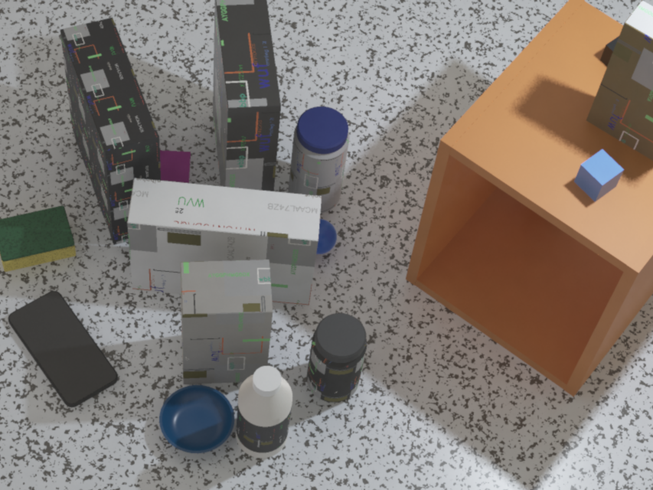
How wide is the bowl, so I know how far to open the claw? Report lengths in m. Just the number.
0.08

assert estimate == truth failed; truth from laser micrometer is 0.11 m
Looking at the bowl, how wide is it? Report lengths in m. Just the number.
0.11

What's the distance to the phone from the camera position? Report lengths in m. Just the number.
2.26

